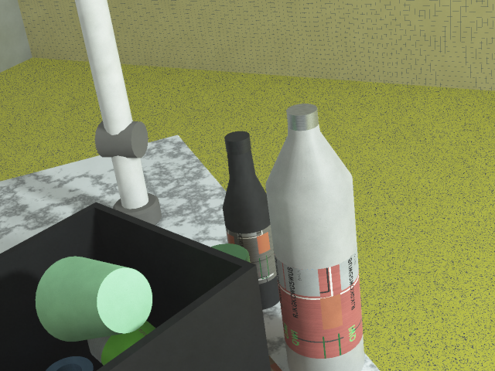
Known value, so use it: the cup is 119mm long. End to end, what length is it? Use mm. 119mm.
